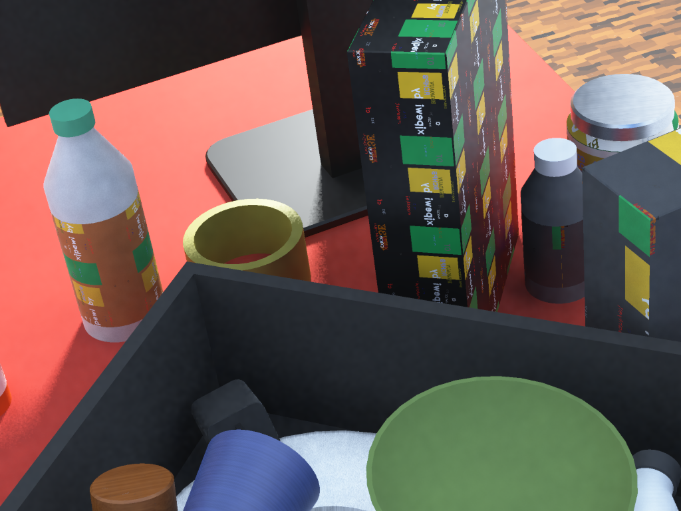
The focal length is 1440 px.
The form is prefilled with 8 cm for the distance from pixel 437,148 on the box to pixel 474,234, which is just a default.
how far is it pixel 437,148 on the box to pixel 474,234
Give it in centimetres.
~10 cm
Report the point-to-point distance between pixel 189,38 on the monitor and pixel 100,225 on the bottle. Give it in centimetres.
My estimate is 18 cm.
